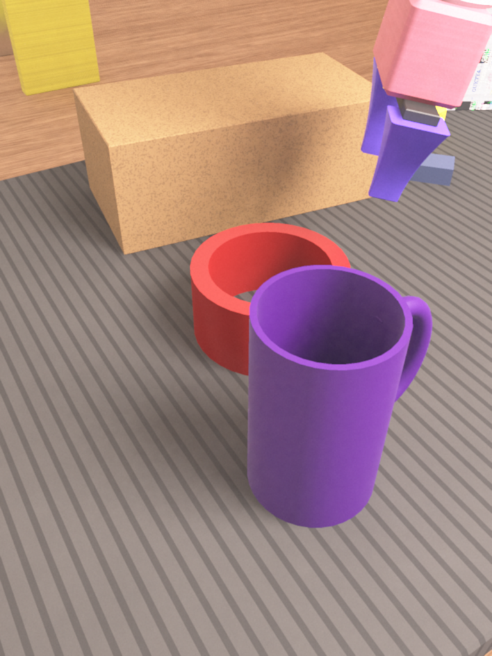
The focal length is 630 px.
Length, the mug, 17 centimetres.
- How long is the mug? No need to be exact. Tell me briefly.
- According to the information above, 17 centimetres.
